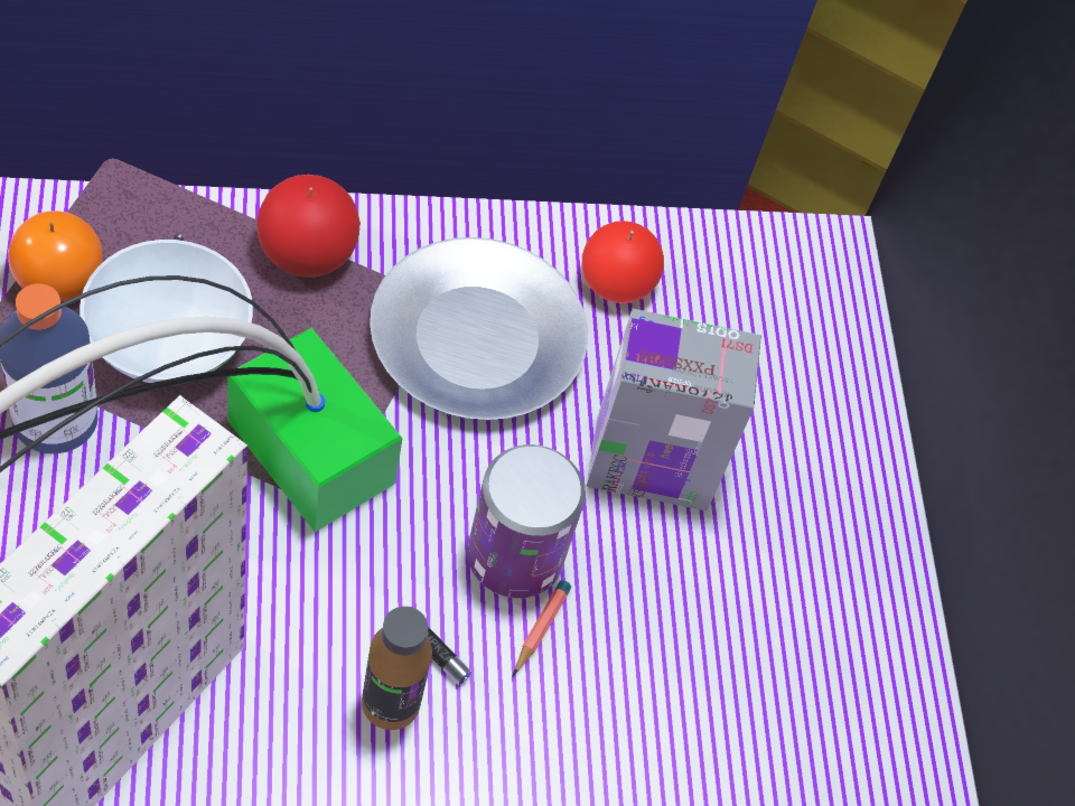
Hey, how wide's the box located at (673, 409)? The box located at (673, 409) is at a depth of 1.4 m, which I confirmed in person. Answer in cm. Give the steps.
Depth: about 140.0 cm (your figure)
Edges: (603, 396), (745, 425)
Size in the image = sqrt((745 - 603)^2 + (425 - 396)^2) = 145 px
Focal length: about 1860 px
True size = depth * size in the image / focal length = 140.0 * 145 / 1860 = 10.9 cm
